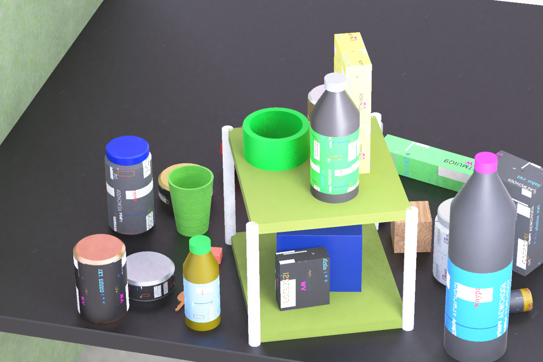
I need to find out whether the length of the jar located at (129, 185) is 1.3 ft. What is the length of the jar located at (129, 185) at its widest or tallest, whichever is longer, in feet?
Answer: approx. 0.5 ft
